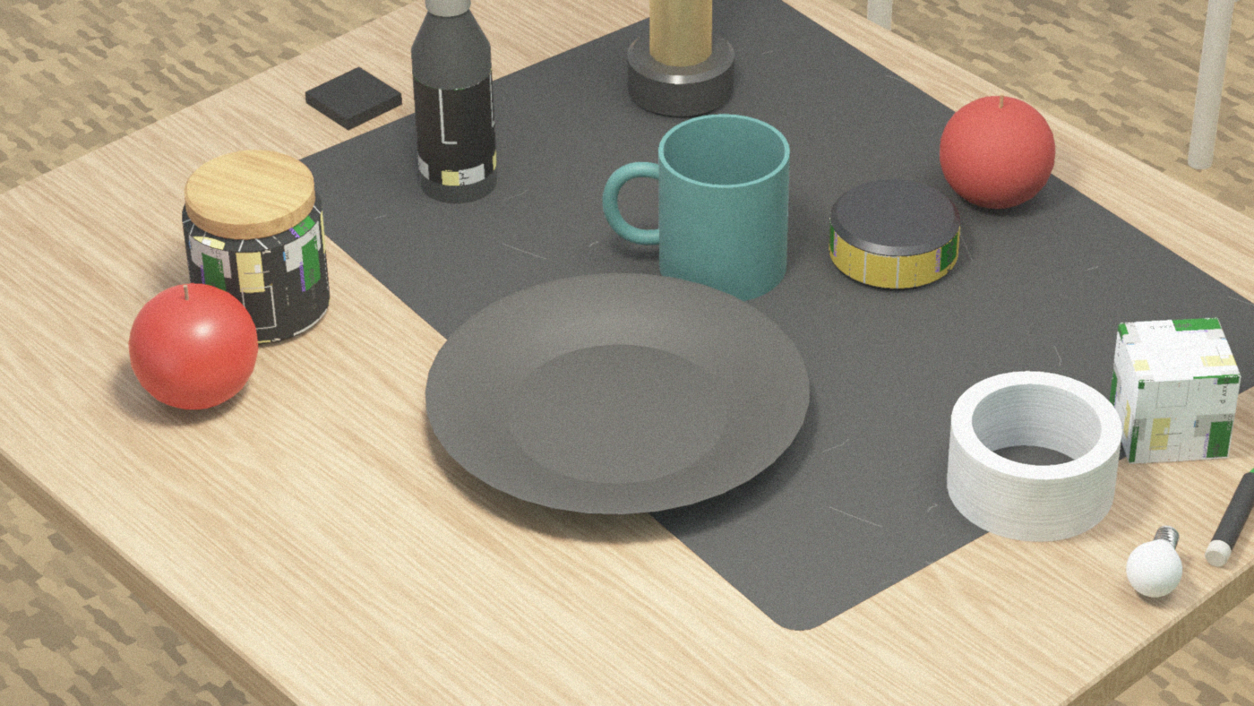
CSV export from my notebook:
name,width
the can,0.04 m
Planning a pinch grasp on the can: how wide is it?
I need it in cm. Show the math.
Real size ≈ 4.0 cm (as stated)
No estimate is needed, so the answer is 4.0 cm.
